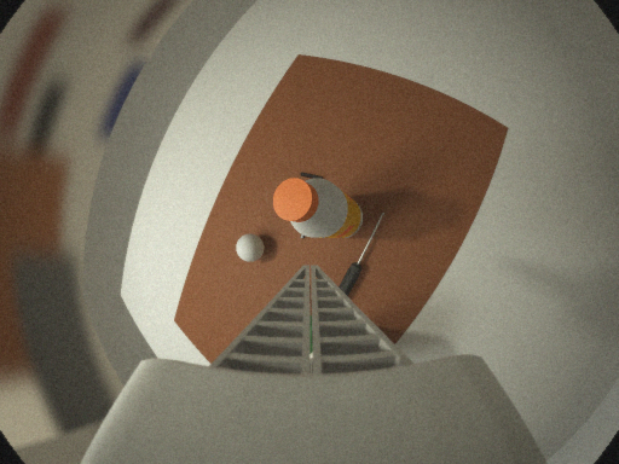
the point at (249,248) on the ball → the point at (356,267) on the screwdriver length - 5.5 inches.
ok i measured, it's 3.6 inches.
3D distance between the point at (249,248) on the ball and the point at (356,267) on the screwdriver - 3.6 inches.
